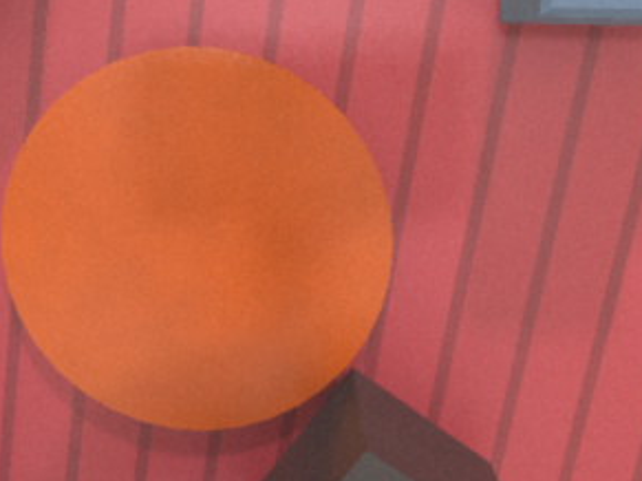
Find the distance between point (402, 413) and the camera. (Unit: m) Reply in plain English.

I'd estimate 0.185 m.

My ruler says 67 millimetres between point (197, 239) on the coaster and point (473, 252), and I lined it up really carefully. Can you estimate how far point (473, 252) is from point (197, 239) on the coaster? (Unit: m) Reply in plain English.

0.067 m

